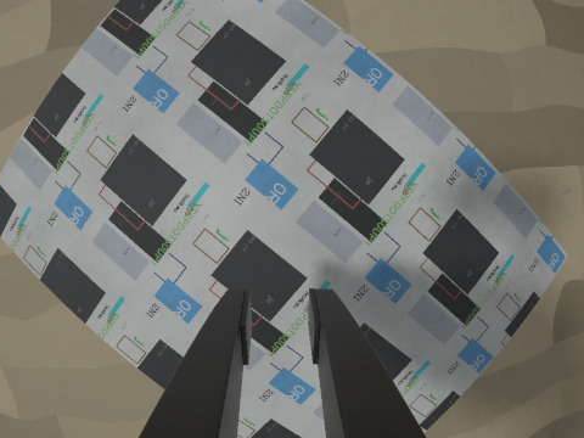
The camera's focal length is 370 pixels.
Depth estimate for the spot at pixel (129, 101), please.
It's roughly 0.17 m from the lens.

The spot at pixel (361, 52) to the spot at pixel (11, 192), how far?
Straight line: 0.209 m.

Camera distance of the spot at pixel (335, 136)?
0.175 m.

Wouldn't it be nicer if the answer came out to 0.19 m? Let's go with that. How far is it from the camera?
I'd estimate 0.175 m.

